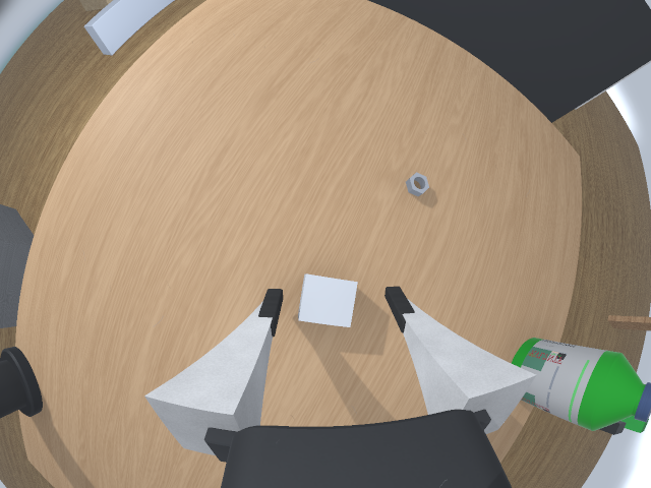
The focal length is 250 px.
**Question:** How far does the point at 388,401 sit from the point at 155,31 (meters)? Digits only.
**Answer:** 1.777

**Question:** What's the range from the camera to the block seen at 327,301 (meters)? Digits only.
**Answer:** 0.155

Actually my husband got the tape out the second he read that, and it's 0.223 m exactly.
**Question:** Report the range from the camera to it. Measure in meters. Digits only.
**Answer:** 0.223

